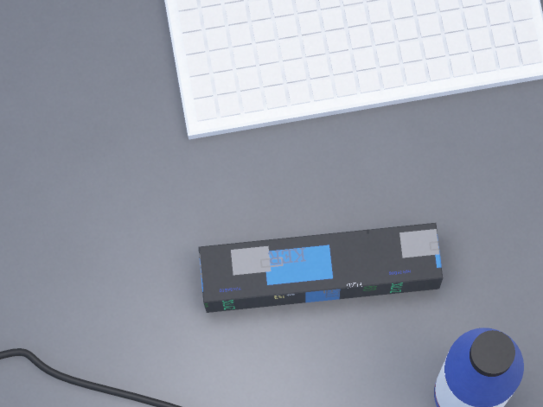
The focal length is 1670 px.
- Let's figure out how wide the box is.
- 0.051 metres.
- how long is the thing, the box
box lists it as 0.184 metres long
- 0.184 metres.
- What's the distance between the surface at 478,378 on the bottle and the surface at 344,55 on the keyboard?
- 0.329 metres.
